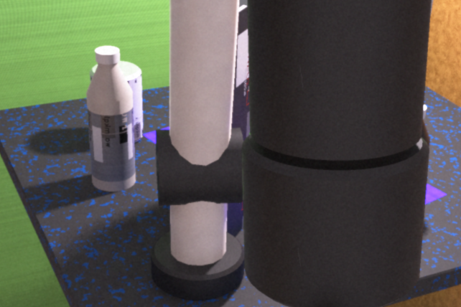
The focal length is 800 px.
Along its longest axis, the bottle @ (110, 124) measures 0.19 meters.
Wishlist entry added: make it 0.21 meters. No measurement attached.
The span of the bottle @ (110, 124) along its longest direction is 0.19 meters.
